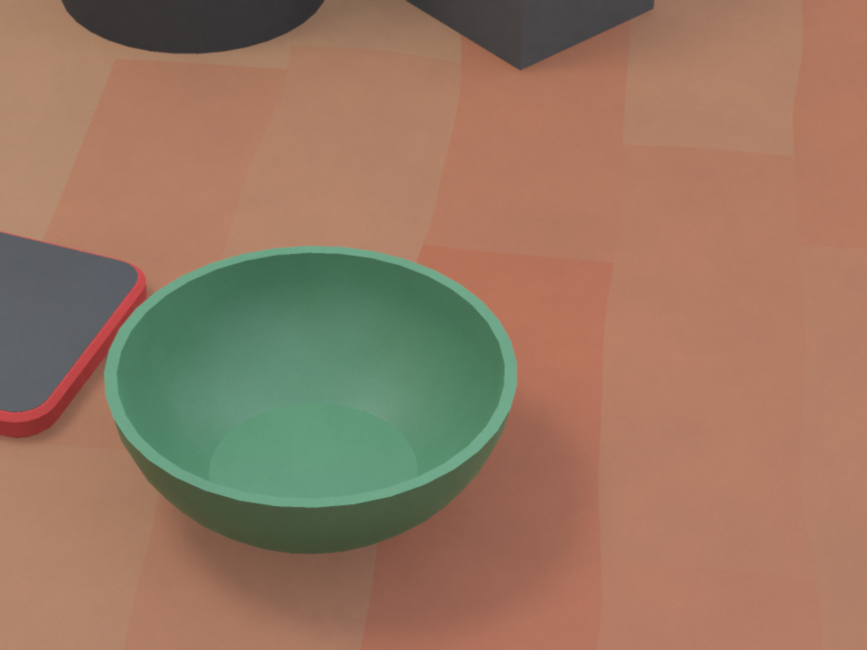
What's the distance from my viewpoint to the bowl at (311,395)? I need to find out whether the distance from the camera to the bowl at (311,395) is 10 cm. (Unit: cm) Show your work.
Physical size ≈ 9.5 cm
Endpoints: (107, 399), (512, 399)
Size in pixels = 512 − 107 = 405 px
Focal length ≈ 2420 px
Depth = focal length × physical size ÷ size in pixels = 2420 × 9.5 ÷ 405 = 56.8 cm
